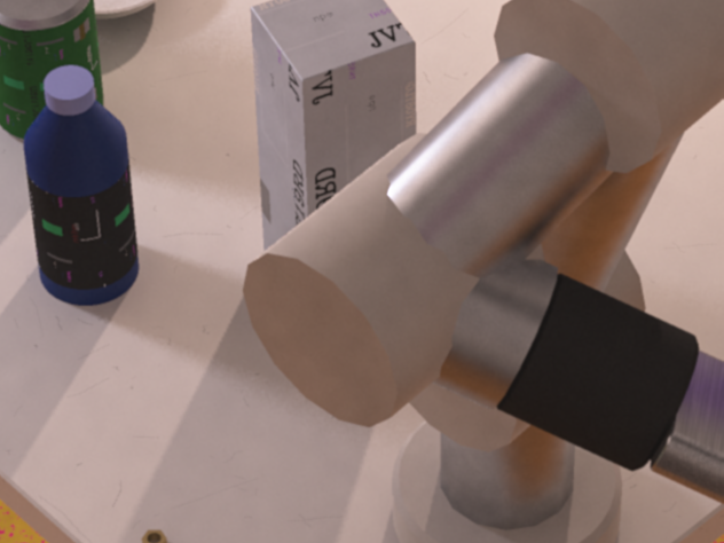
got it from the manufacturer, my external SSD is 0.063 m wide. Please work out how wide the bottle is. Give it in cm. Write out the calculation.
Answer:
Depth ≈ 202.4 cm
Edge pixels: (29, 190), (130, 180)
Size in pixels = √((130 - 29)² + (190 - 180)²) = 101 px
Focal length ≈ 3300 px
True size = depth · size in pixels / focal length = 202.4 · 101 / 3300 = 6.2 cm
